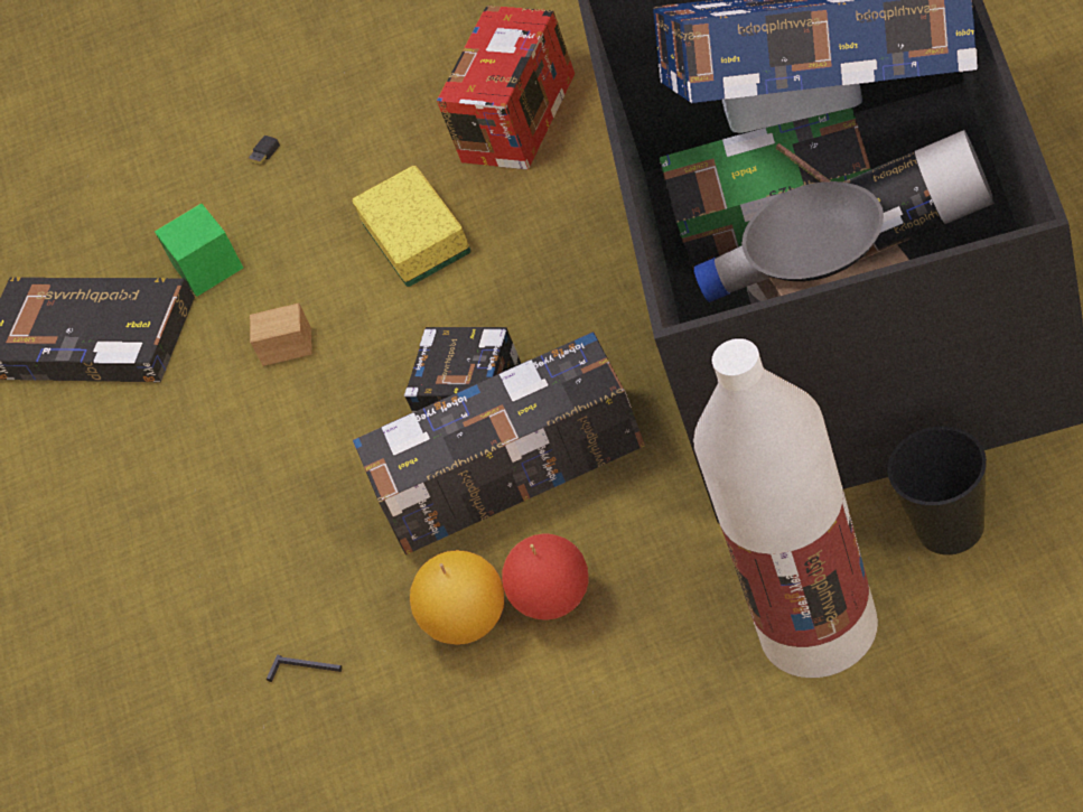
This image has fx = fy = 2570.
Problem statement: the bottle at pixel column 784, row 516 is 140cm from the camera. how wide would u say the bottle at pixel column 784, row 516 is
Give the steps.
Distance from the camera: about 140.0 cm (given)
Edge pixels: (722, 527), (842, 487)
Span in pixels = sqrt((842 - 722)^2 + (527 - 487)^2) = 126 px
True span = distance from the camera * span in pixels / focal length = 140.0 * 126 / 2570 = 6.9 cm
